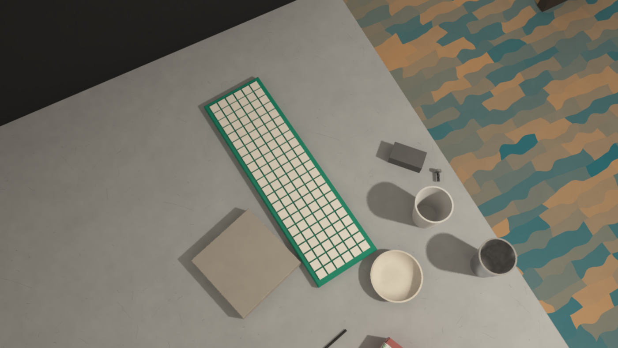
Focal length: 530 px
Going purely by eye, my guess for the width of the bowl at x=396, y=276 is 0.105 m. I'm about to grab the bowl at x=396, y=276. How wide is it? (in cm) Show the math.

Distance: about 96.4 cm
Opposite edges: (370, 276), (422, 276)
Apparent size = 422 - 370 = 52 px
Actual size = distance * apparent size / focal length = 96.4 * 52 / 530 = 9.5 cm
